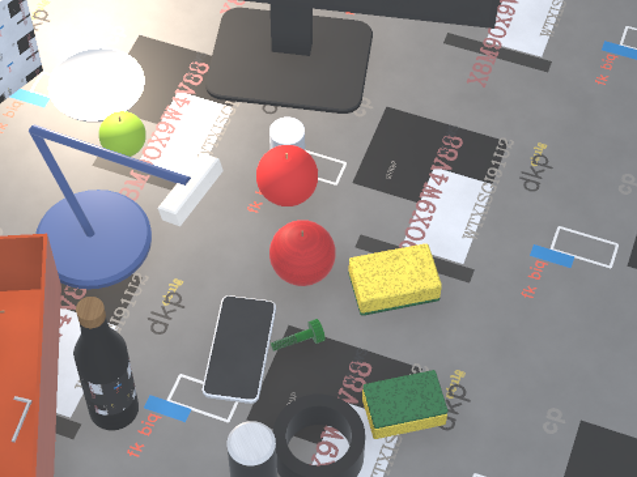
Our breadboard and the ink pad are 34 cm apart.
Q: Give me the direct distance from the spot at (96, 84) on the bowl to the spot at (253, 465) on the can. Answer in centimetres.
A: Somewhere around 69 cm.
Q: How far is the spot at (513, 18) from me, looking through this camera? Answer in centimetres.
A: About 212 cm from the camera.
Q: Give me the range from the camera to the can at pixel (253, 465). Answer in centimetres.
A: About 158 cm from the camera.
